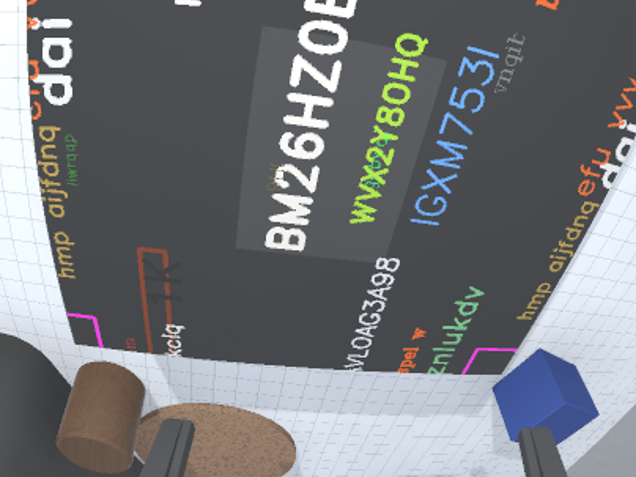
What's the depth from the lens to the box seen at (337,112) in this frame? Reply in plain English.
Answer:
I'd say 92 mm.
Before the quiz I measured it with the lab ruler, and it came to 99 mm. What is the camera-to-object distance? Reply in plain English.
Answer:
The camera is 99 mm from the box seen at (337,112).
